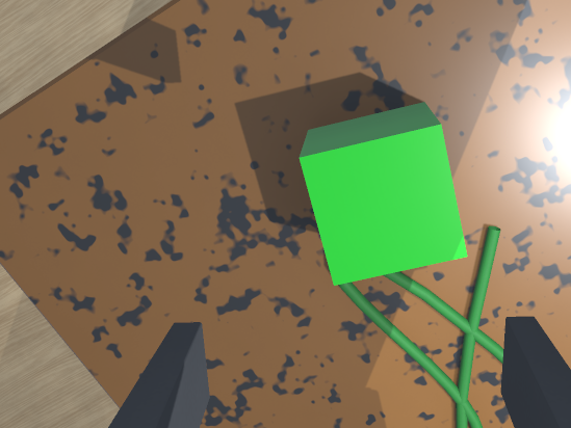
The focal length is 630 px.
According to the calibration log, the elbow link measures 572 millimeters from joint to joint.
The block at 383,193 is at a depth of 216 millimeters.
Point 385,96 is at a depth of 253 millimeters.
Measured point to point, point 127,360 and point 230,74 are 144 millimeters apart.
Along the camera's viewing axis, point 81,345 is 305 millimeters out.
